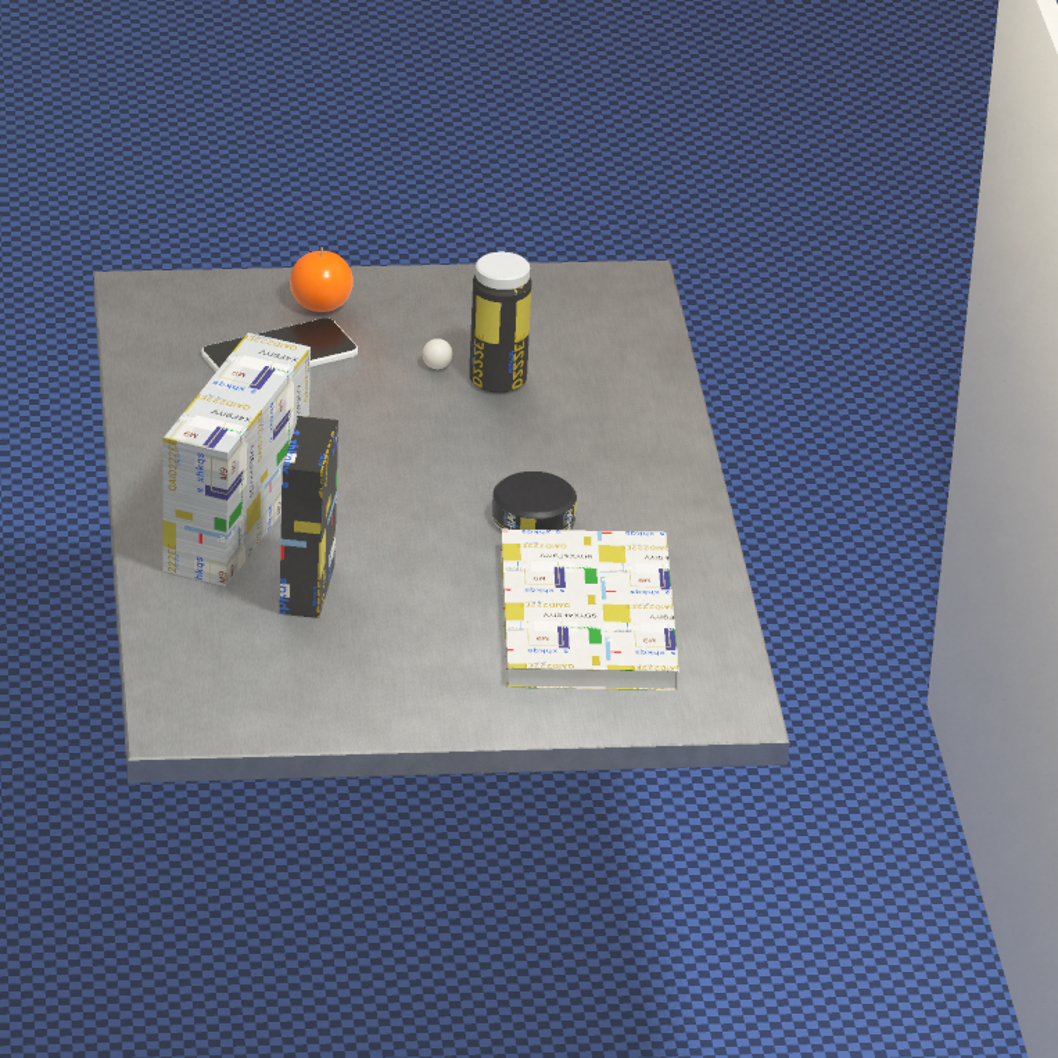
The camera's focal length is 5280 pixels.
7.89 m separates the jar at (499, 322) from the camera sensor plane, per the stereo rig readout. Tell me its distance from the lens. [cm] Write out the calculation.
Distance from the camera = 789.0 cm (as stated)
So the depth is 789.0 cm.
